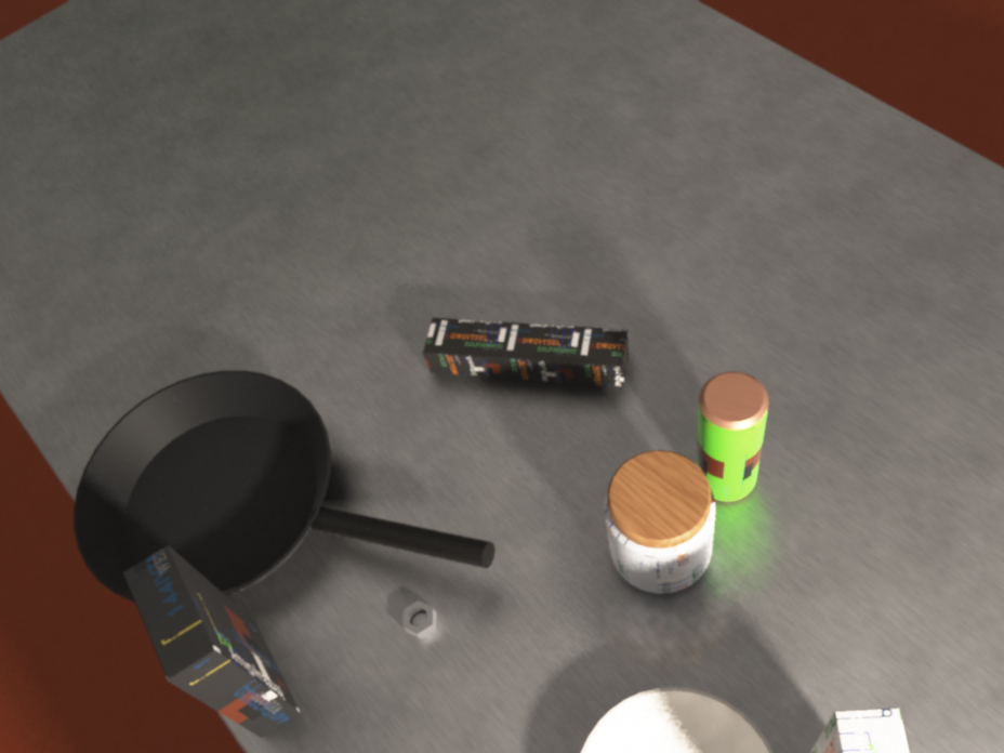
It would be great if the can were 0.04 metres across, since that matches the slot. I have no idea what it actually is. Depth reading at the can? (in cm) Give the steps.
True size ≈ 4.9 cm
Edge pixels: (698, 433), (762, 438)
Size in pixels = √((762 − 698)² + (438 − 433)²) = 64 px
Focal length ≈ 950 px
Depth = focal length × true size ÷ size in pixels = 950 × 4.9 ÷ 64 = 72.7 cm
